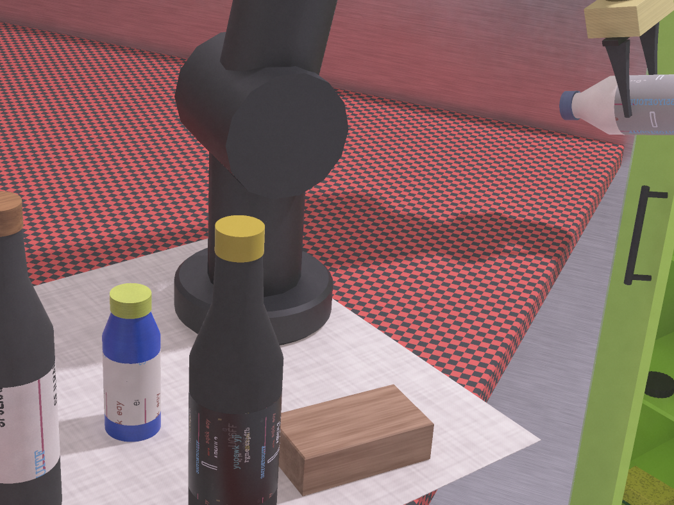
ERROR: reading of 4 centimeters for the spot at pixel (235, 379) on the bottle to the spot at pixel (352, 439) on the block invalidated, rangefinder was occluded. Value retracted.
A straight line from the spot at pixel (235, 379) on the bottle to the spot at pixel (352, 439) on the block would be 16 centimeters long.
